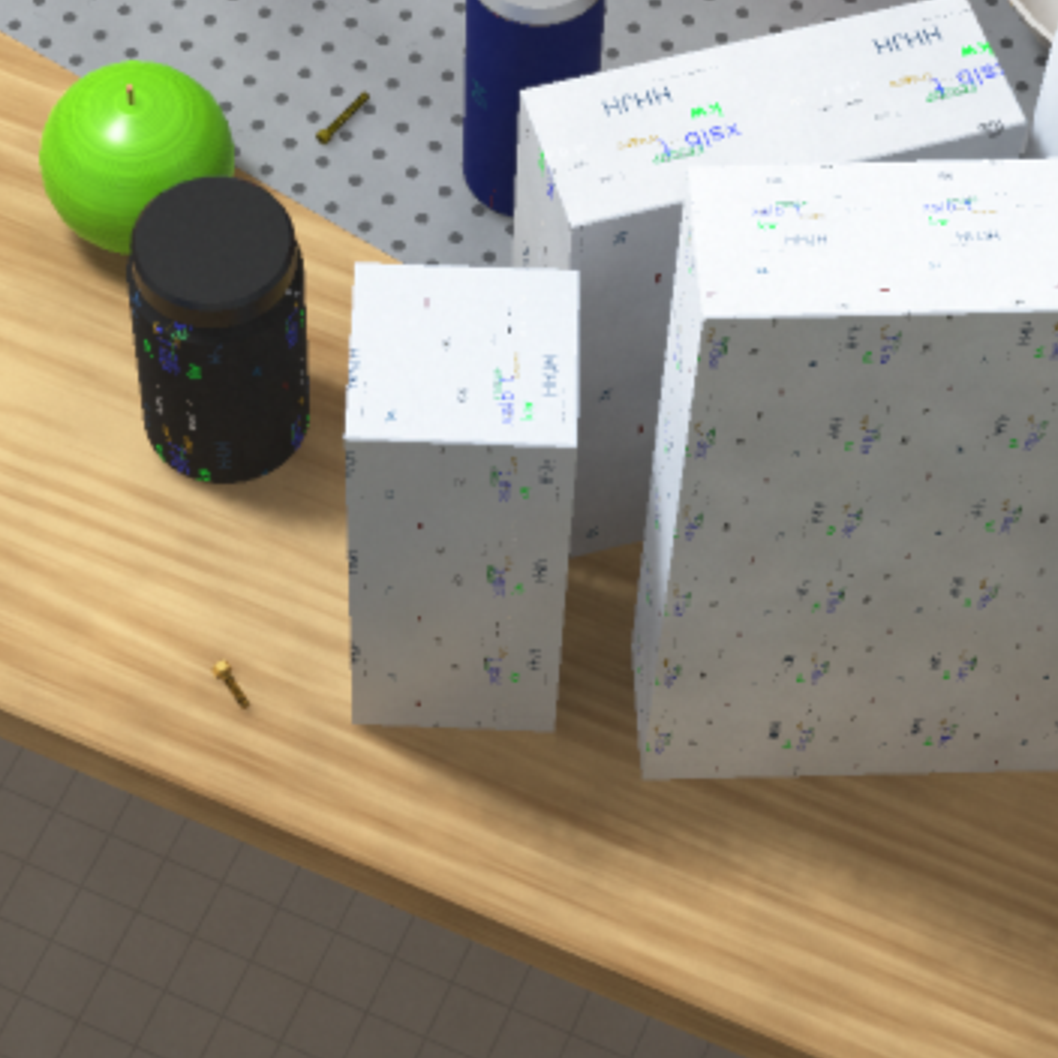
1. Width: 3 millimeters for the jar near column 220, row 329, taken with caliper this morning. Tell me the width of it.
I think there's been a mix-up: it looks like 62 millimeters, not 3 millimeters.
